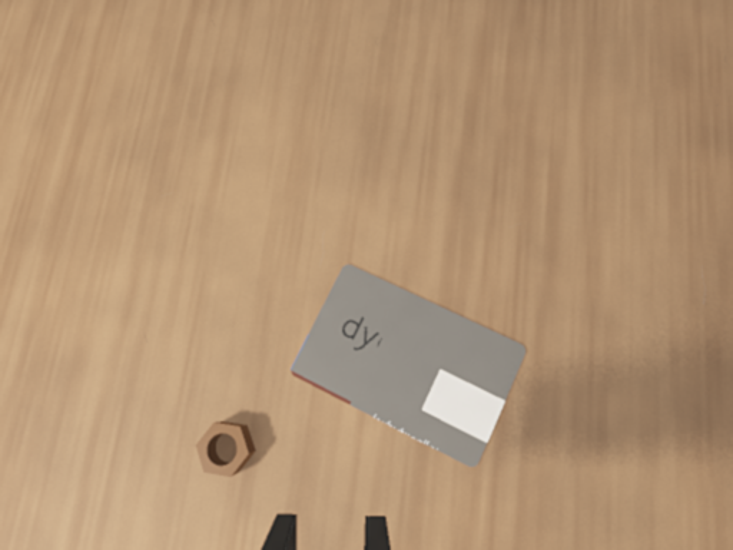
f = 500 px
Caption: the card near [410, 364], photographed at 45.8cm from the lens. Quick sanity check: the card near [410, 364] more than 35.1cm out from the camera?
yep

